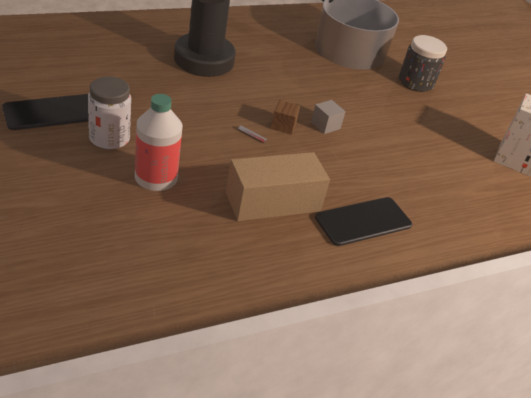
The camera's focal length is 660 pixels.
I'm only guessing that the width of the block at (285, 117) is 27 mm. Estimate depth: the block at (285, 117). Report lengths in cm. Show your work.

Physical size: about 4.4 cm
Edge pixels: (273, 114), (296, 120)
Apparent size = sqrt((296 - 273)^2 + (120 - 114)^2) = 24 px
Depth = focal length * physical size / apparent size = 660 * 4.4 / 24 = 121.0 cm
